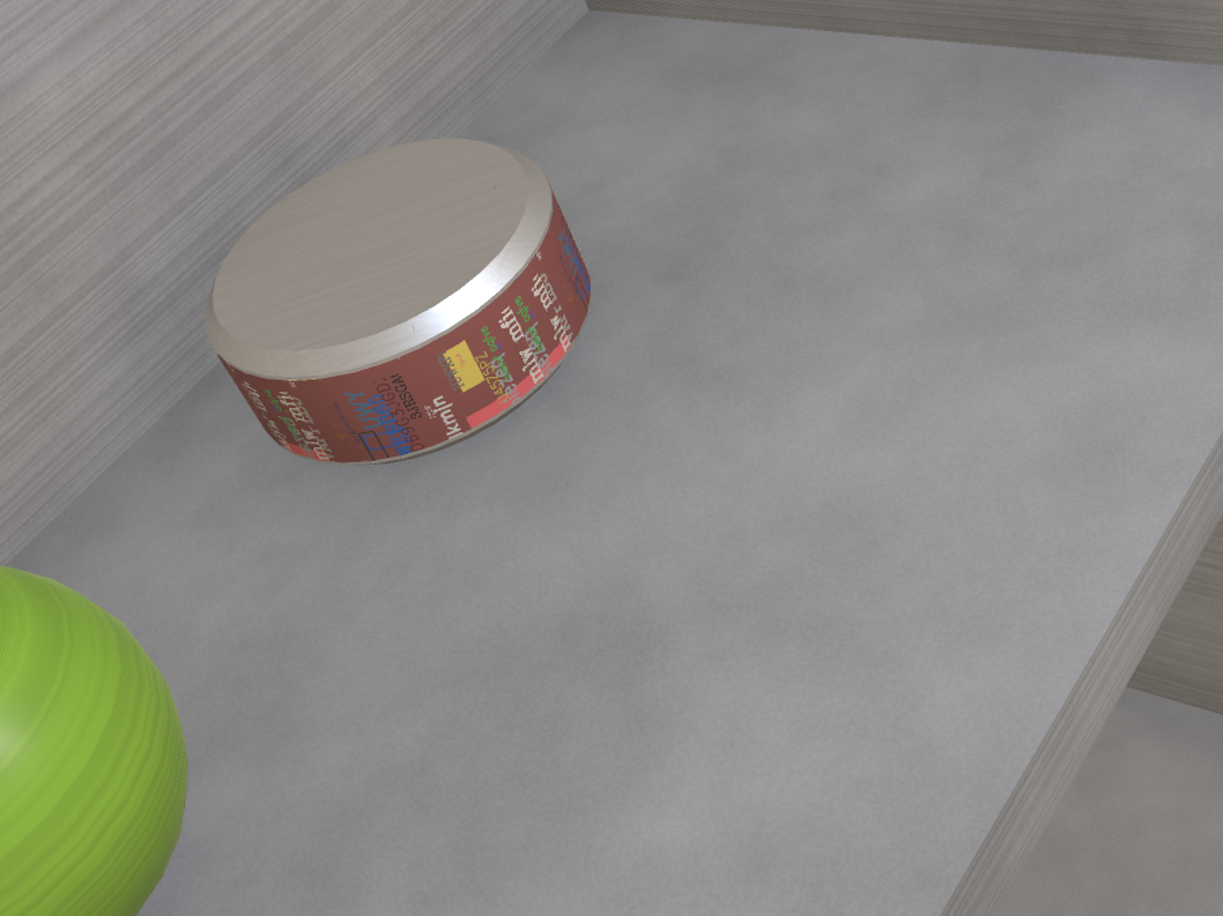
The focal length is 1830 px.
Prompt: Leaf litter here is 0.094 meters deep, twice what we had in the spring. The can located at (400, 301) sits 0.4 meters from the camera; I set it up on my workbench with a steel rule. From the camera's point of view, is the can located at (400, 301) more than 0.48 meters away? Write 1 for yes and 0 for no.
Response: 0

